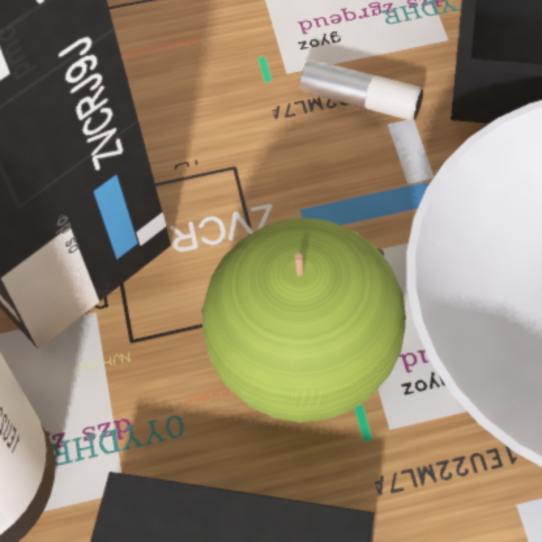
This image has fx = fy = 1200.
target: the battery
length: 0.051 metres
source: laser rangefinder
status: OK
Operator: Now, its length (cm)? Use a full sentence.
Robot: The longest visible dimension of the battery is 5.1 centimetres.
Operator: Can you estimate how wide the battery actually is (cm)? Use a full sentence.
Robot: The battery has a width of 1.3 centimetres.
